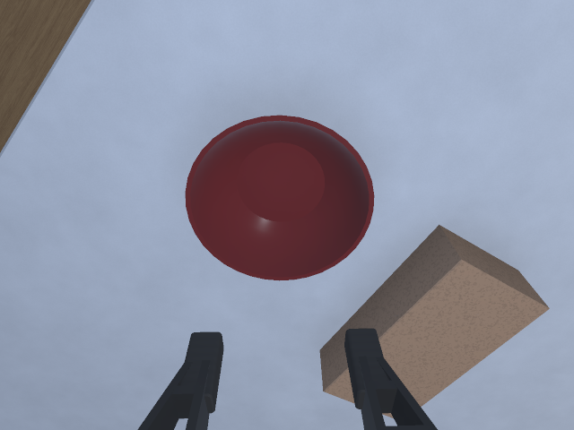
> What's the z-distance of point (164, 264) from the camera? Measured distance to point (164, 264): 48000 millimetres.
48000 millimetres can't be right. It looks like about 298 millimetres.
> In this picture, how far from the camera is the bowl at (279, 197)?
261 millimetres.
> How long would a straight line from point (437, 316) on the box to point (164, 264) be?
208 millimetres.
